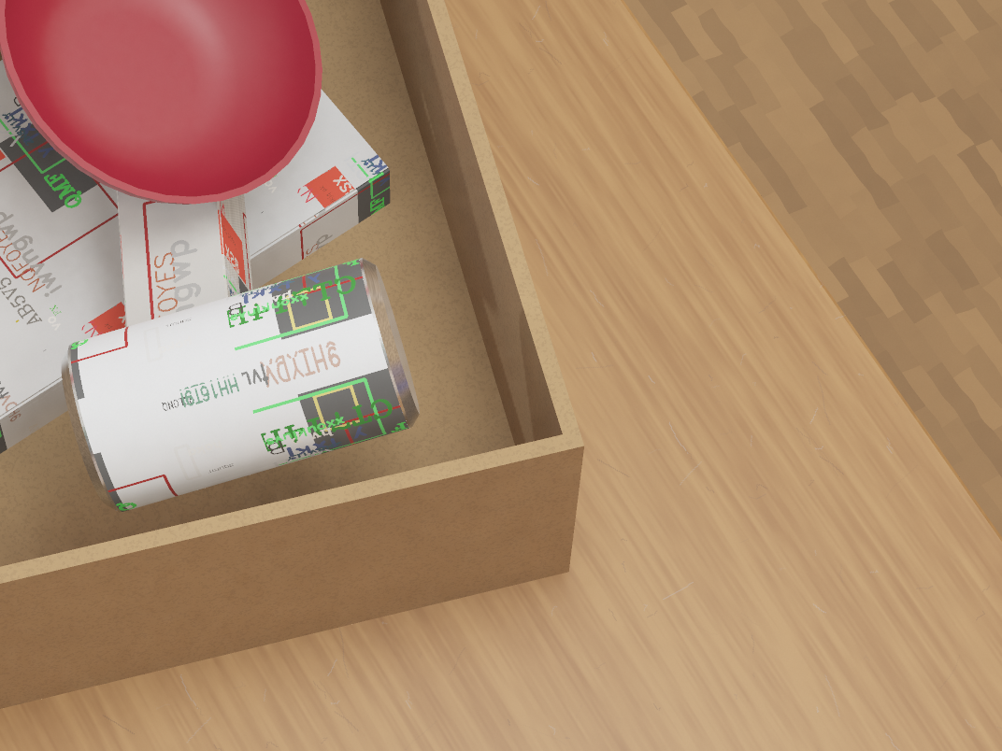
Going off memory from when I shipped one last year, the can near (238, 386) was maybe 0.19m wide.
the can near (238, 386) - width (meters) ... 0.06
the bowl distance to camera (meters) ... 1.24
